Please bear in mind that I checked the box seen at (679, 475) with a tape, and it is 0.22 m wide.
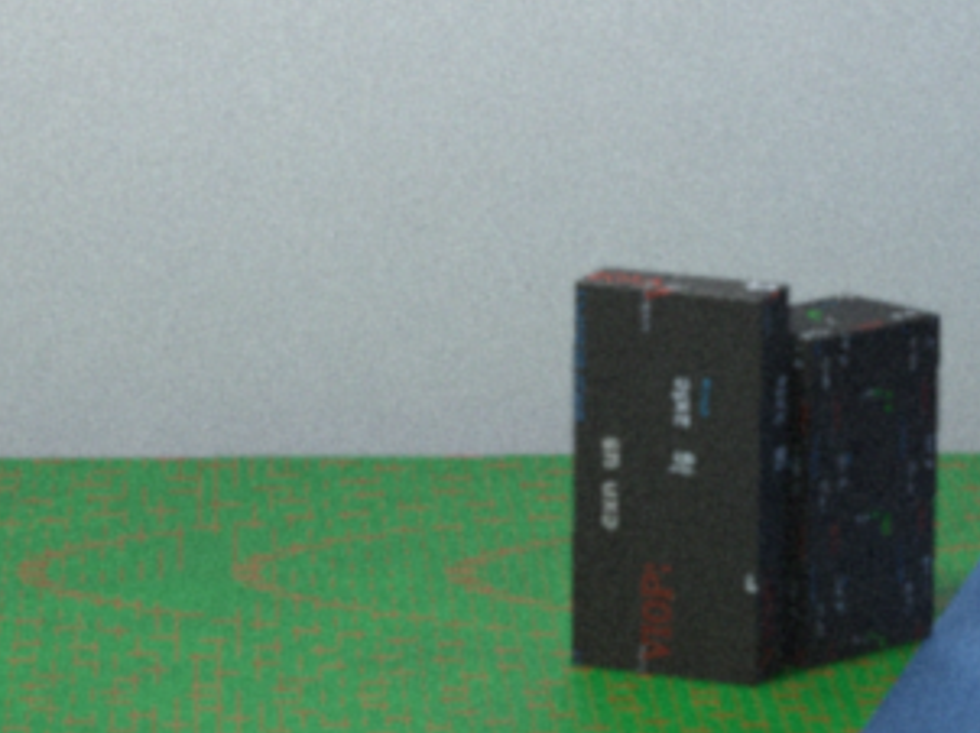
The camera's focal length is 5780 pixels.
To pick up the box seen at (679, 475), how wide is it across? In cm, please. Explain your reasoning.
Physical span = 22.0 cm (as stated)
There's nothing to calculate: the width is 22.0 cm.
